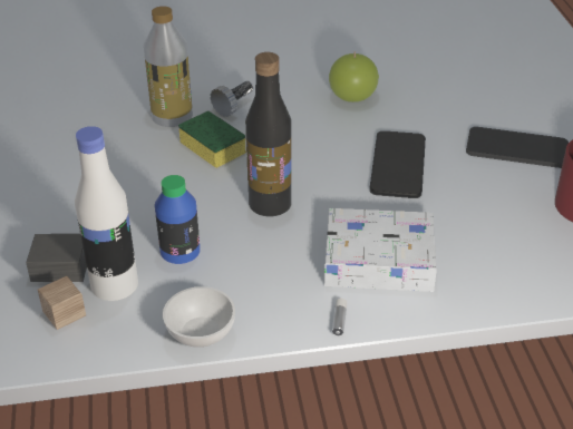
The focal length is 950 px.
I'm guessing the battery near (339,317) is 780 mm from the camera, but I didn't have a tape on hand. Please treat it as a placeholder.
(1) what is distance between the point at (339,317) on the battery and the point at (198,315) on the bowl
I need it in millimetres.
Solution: Just about 170 mm.
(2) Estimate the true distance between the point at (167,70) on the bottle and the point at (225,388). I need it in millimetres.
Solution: ~816 mm
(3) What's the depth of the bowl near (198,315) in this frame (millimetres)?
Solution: Estimated at 1144 mm.
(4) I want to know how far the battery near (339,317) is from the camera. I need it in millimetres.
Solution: That's 1129 mm.
